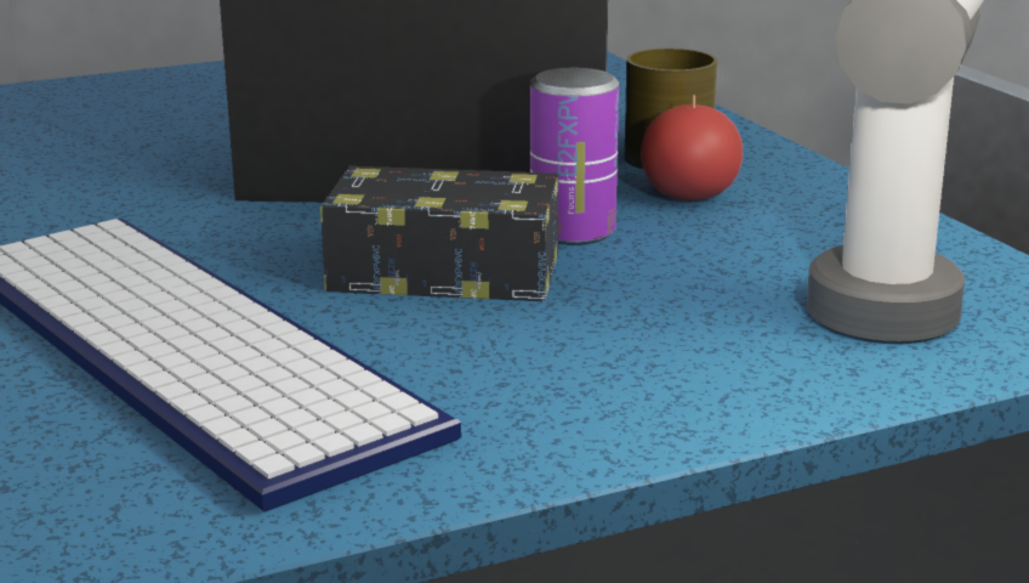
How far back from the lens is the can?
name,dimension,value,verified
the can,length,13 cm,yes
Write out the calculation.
Real span = 13.0 cm (your figure)
Opposite edges: (574, 68), (574, 244)
Span in pixels = 244 − 68 = 176 px
Focal length ≈ 1570 px
Depth = focal length × real span / span in pixels = 1570 × 13.0 / 176 = 116.0 cm
